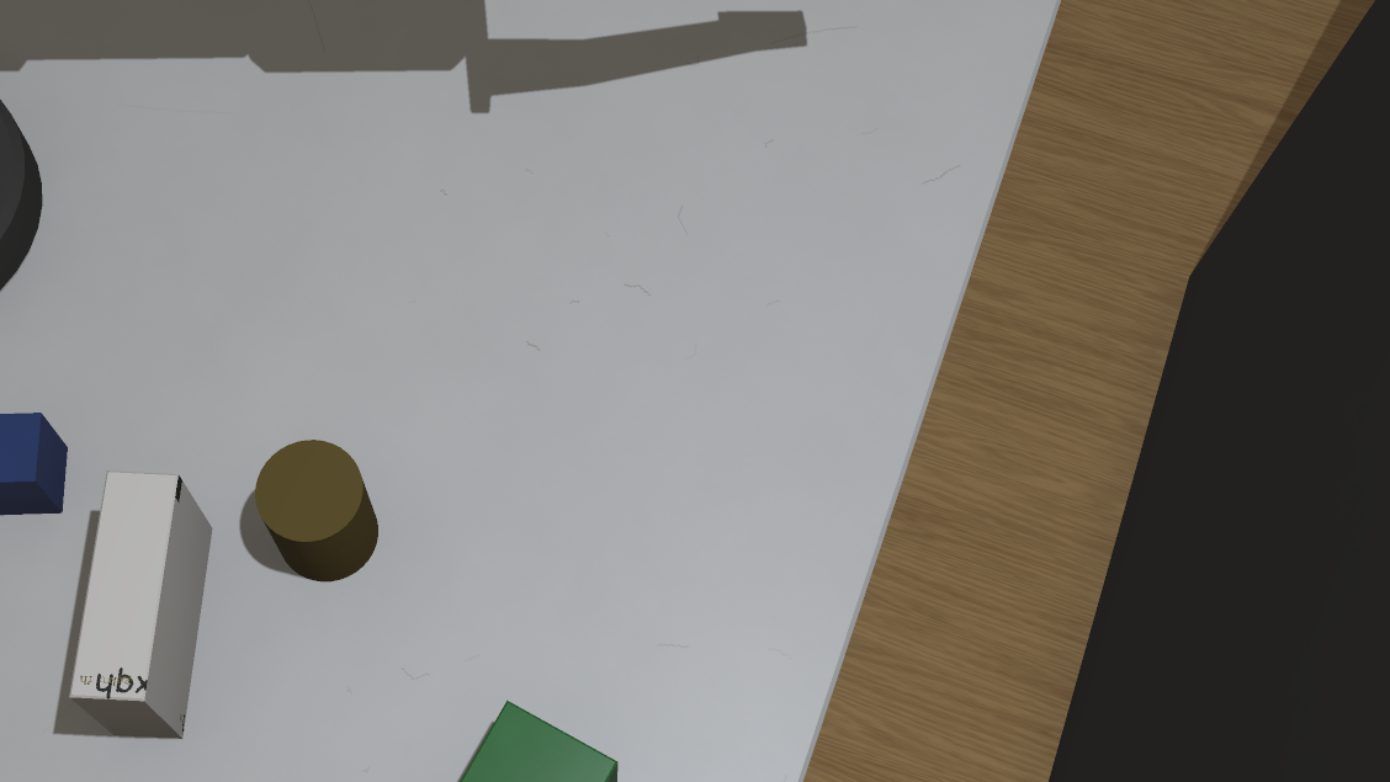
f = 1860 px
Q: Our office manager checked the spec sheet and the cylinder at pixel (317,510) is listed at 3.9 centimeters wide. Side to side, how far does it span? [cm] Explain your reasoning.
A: Physical size ≈ 3.9 cm (your figure)
Answer: 3.9 cm
